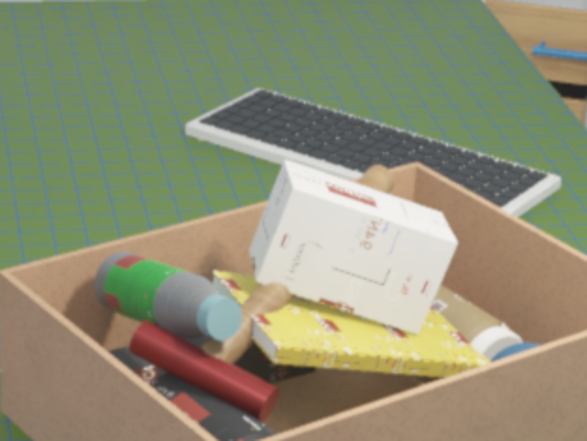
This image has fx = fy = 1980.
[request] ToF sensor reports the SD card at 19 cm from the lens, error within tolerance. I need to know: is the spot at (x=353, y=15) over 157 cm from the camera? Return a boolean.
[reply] true
